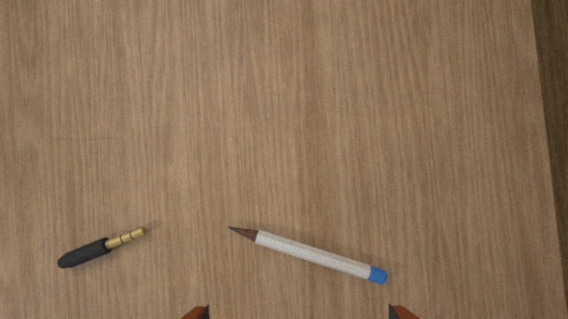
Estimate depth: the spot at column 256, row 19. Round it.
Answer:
The distance from the camera to the spot at column 256, row 19 is 24 cm.
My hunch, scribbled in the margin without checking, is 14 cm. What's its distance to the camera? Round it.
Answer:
Measured from the camera, the spot at column 256, row 19 is 24 cm away.
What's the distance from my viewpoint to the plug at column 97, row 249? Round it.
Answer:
In camera coordinates, the plug at column 97, row 249 has a depth of 23 cm.
